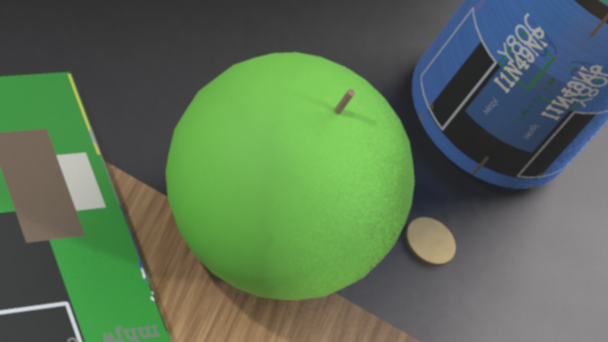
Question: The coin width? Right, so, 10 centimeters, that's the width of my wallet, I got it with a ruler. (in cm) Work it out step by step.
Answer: Distance ≈ 66.8 cm
Edge pixels: (411, 223), (449, 261)
Span in pixels = √((449 - 411)² + (261 - 223)²) = 54 px
Focal length ≈ 1900 px
True span = distance × span in pixels / focal length = 66.8 × 54 / 1900 = 1.9 cm
